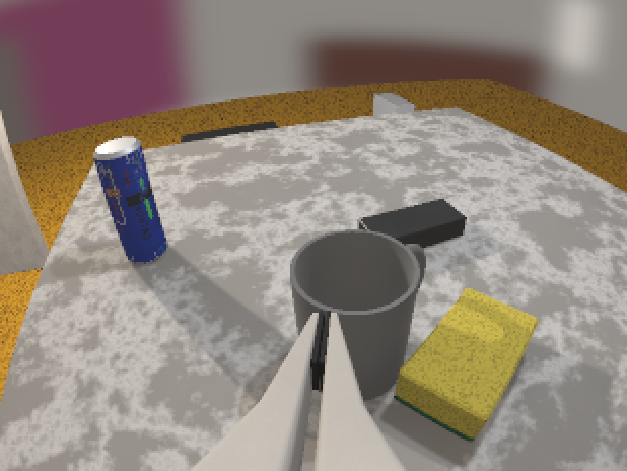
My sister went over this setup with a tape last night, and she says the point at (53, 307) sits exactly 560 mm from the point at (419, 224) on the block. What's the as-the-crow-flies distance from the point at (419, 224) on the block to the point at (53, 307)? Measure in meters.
0.56 m
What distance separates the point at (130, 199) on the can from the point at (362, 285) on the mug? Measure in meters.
approximately 0.328 m
